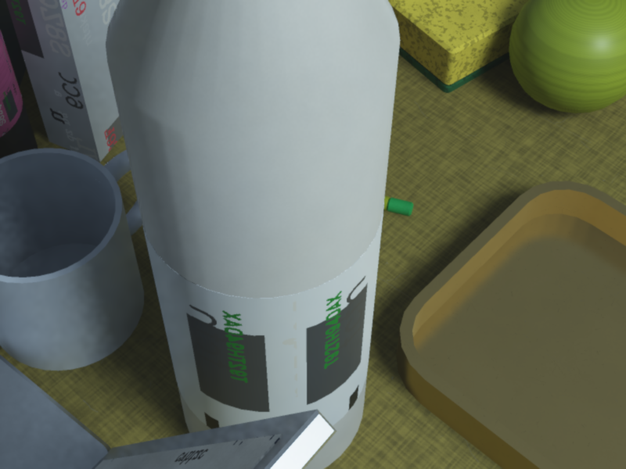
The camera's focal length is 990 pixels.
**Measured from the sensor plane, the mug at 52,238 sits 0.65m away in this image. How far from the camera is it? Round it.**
0.65m

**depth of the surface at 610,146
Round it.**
0.72m

